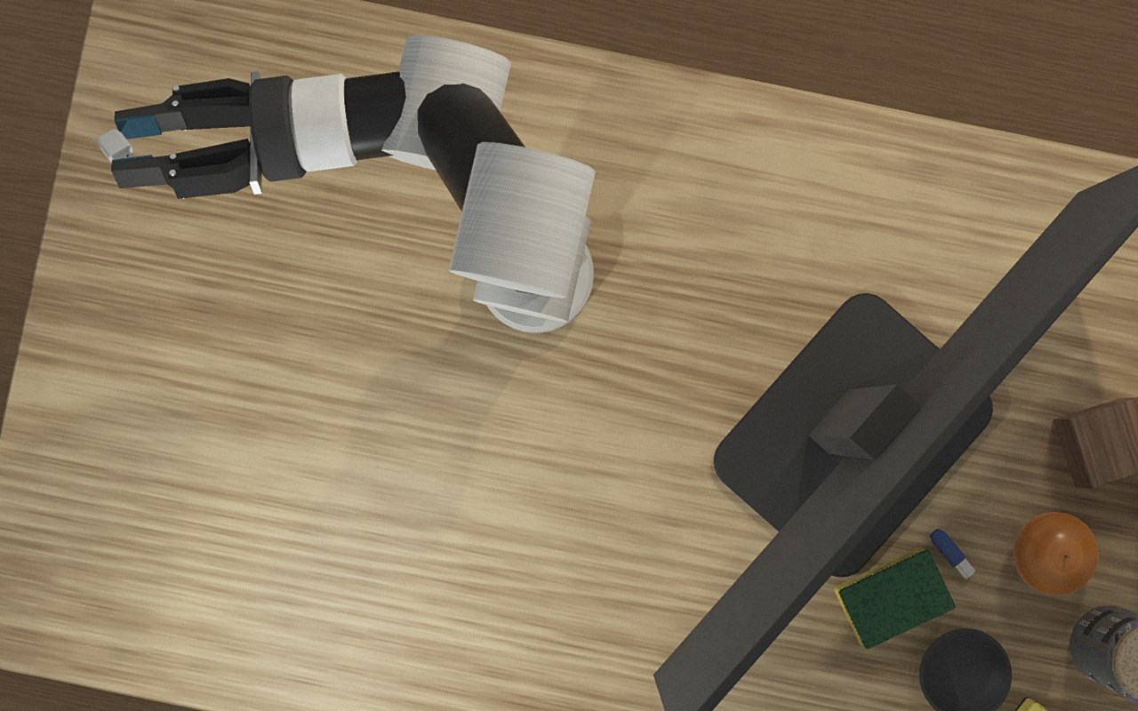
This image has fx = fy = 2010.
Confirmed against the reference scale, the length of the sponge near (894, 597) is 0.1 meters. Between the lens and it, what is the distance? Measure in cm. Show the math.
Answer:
Actual size: about 10.0 cm (given)
Endpoints: (848, 619), (941, 575)
Size in the image = sqrt((941 - 848)^2 + (619 - 575)^2) = 103 px
Depth = focal length * actual size / size in the image = 2010 * 10.0 / 103 = 195.1 cm
